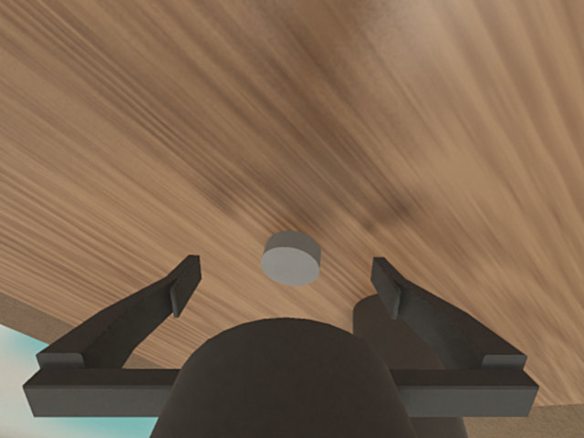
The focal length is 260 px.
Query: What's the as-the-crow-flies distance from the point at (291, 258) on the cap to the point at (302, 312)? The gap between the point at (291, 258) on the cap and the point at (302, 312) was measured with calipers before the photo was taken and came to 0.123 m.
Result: 0.123 m
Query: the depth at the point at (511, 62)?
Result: 0.132 m
